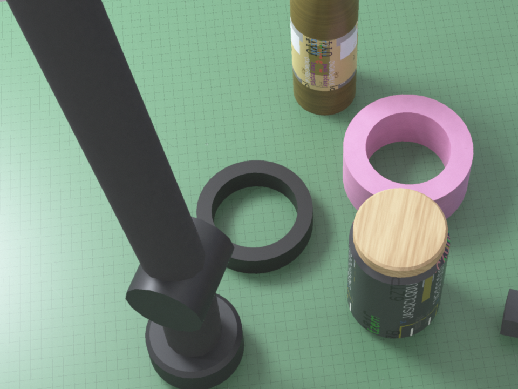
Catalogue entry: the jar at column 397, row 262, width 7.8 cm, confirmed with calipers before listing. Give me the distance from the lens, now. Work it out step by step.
Physical size ≈ 7.8 cm (from the question)
Endpoints: (348, 261), (446, 264)
Apparent size = √((446 - 348)² + (264 - 261)²) = 98 px
Focal length ≈ 1260 px
Distance from the camera = focal length × physical size / apparent size = 1260 × 7.8 / 98 = 100.3 cm
